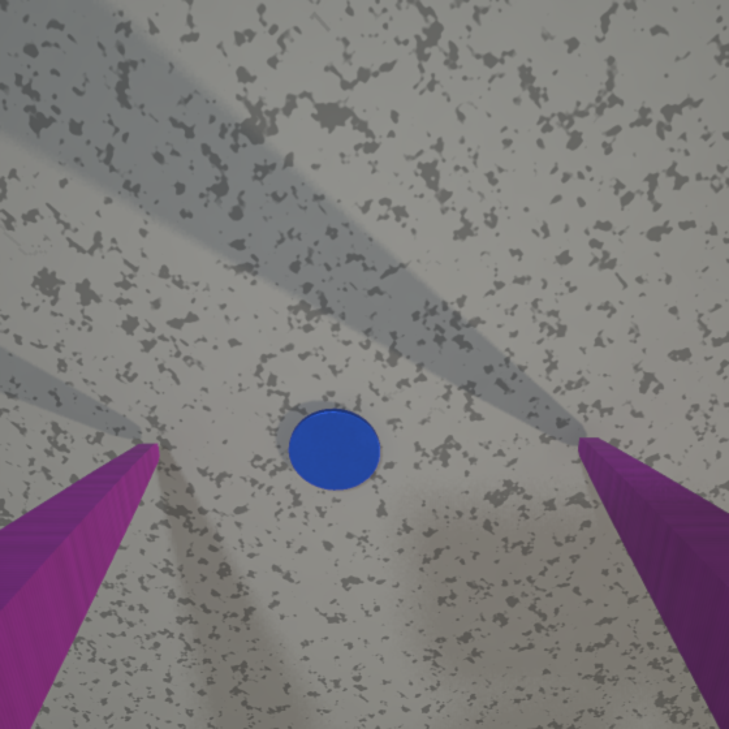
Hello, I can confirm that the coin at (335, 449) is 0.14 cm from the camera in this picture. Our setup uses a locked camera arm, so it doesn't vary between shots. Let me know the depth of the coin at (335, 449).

About 0.142 m, going by the photo. Is 0.14 cm a typo?

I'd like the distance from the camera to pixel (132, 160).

0.118 m.

